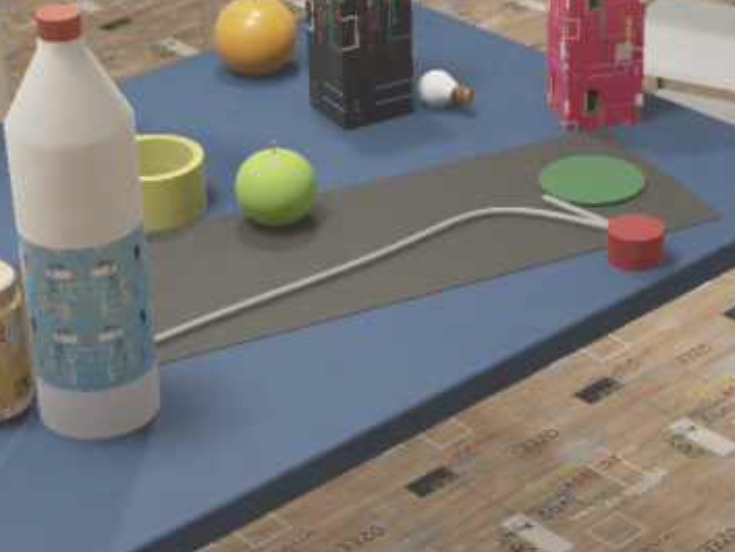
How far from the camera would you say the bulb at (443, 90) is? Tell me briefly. About 2 m.
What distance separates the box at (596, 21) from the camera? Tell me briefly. Approximately 1.92 m.
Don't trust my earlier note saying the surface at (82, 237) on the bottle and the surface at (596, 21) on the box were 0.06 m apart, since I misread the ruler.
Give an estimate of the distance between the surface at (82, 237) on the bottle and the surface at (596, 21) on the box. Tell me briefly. I get 0.65 m.
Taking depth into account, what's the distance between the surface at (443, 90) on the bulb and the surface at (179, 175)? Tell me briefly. It comes to 0.32 m.
